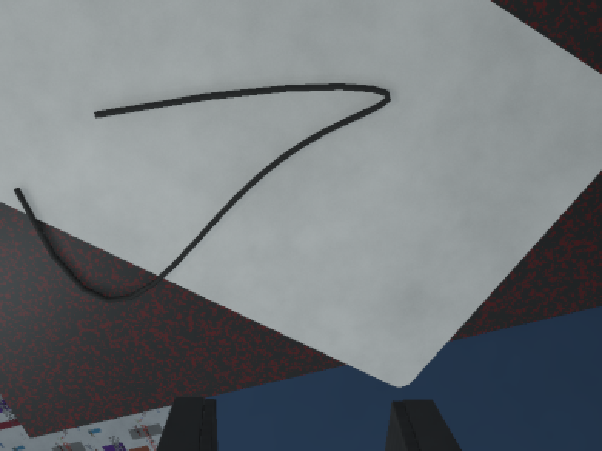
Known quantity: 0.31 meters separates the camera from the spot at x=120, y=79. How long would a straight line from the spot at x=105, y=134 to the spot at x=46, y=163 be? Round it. approximately 0.04 meters
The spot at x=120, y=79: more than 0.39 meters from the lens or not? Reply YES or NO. NO
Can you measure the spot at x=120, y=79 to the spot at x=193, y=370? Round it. approximately 0.21 meters
